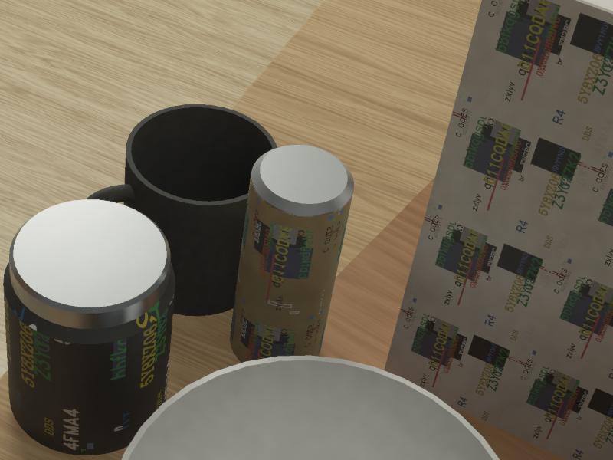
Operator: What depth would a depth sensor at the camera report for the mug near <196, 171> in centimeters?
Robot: About 78.5 cm.
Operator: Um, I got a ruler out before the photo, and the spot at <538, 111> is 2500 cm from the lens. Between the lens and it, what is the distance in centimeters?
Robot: That 2500 cm doesn't fit this picture. I'd estimate 58.1 cm.
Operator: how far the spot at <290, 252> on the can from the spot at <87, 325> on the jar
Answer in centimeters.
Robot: About 11.3 cm.
